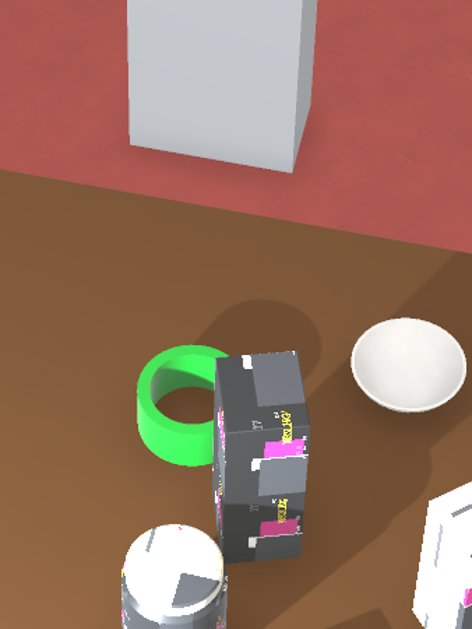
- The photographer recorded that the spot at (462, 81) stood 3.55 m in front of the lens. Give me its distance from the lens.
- 3.55 m
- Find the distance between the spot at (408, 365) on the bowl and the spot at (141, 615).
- about 0.4 m
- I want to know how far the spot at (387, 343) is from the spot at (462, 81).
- about 1.51 m
